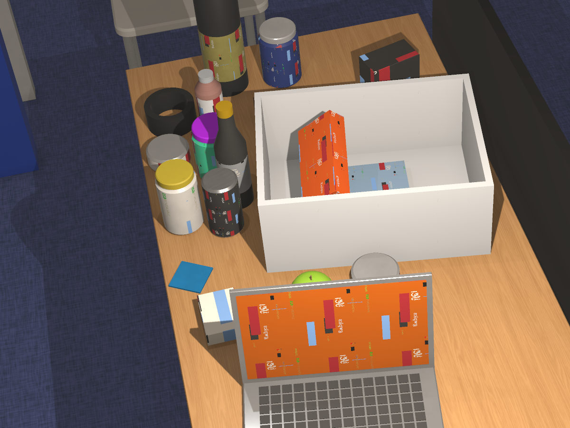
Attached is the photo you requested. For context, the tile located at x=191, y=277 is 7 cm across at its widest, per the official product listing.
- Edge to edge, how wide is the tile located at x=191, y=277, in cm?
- 7 cm.
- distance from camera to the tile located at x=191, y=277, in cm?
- About 252 cm.
